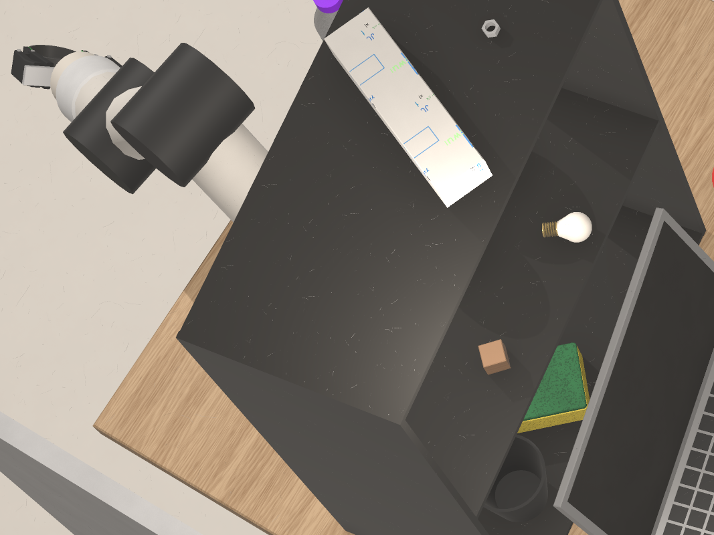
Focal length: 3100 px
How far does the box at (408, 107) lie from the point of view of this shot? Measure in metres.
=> 2.55m
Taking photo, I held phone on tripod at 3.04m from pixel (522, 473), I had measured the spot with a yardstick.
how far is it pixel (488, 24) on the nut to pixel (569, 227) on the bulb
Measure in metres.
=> 0.27m
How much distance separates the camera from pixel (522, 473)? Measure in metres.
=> 3.04m
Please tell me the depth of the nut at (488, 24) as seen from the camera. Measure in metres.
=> 2.59m
